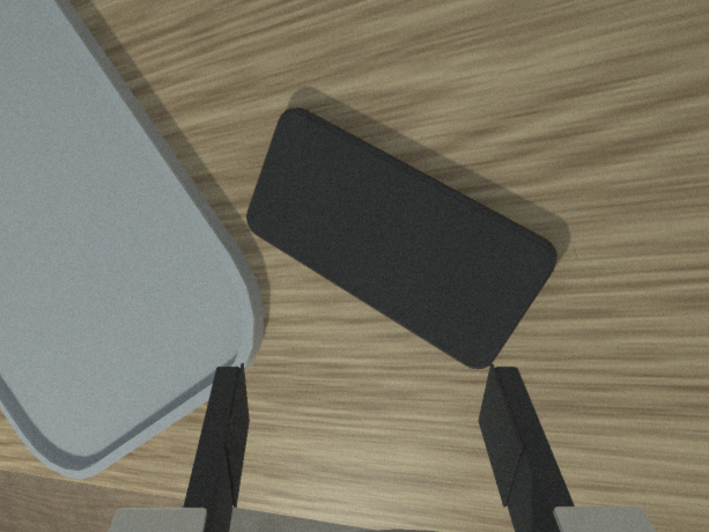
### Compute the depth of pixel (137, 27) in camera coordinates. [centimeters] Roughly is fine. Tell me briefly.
31 cm from the camera.

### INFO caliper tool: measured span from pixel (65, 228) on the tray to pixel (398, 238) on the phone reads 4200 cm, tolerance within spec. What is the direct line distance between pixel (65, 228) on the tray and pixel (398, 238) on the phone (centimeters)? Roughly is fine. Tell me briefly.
4200 cm can't be right. It looks like about 24 cm.

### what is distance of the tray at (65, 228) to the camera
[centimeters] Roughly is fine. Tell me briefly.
Looks like 38 cm.

